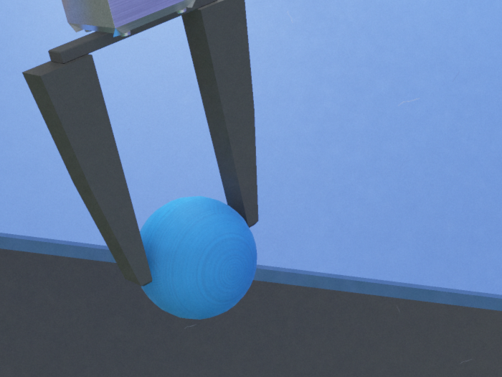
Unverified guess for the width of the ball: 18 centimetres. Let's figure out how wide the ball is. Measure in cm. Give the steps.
Depth ~ 56.5 cm
Edges: (147, 258), (256, 257)
Apparent size = sqrt((256 - 147)**2 + (258 - 257)**2) = 109 px
Focal length ~ 1080 px
Real size = depth * apparent size / focal length = 56.5 * 109 / 1080 = 5.7 cm
